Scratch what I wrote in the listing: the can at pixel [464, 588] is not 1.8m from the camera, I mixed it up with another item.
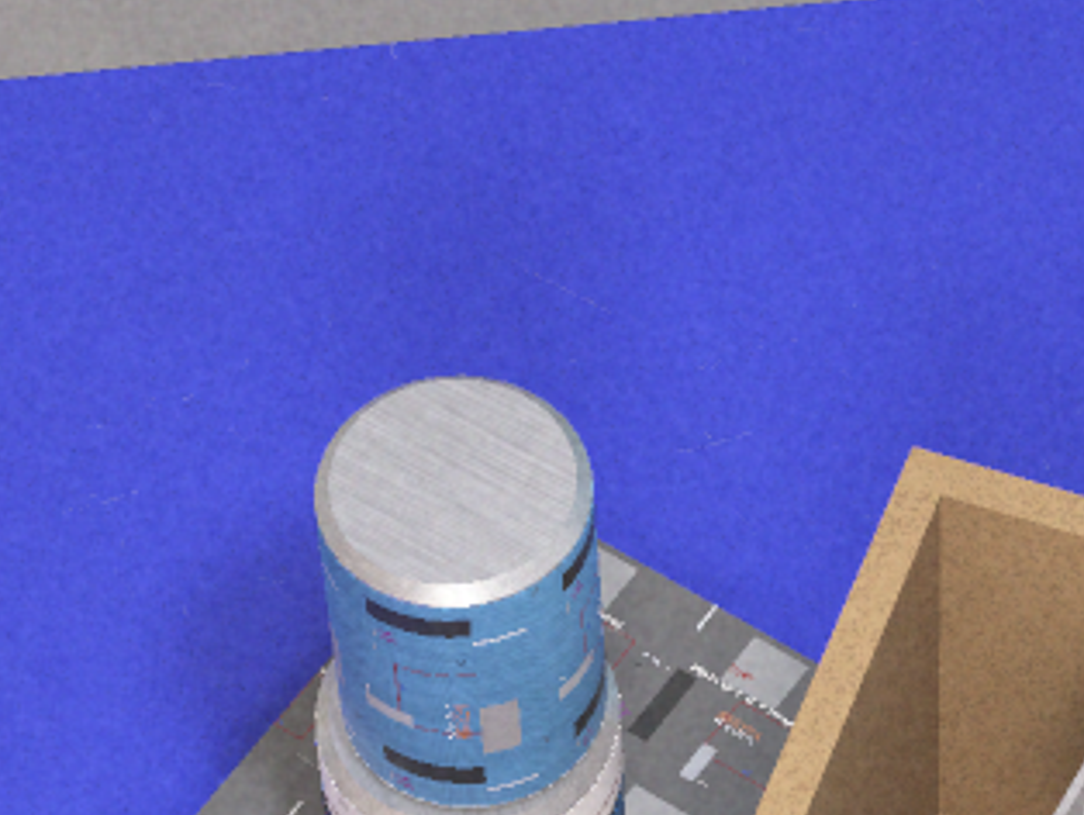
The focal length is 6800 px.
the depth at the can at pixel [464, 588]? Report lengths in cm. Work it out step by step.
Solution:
True size ≈ 7.2 cm
Edge pixels: (330, 603), (598, 580)
Apparent size = √((598 − 330)² + (603 − 580)²) = 269 px
Distance from the camera = focal length × true size ÷ apparent size = 6800 × 7.2 ÷ 269 = 182.0 cm
